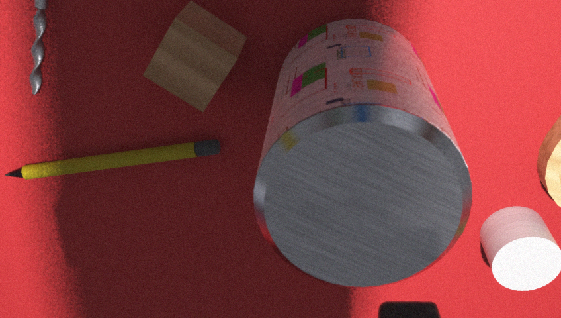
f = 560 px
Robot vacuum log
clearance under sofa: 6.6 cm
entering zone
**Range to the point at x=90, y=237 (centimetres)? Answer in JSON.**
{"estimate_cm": 34.5}

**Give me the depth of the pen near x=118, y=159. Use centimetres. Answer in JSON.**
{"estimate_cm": 30.7}

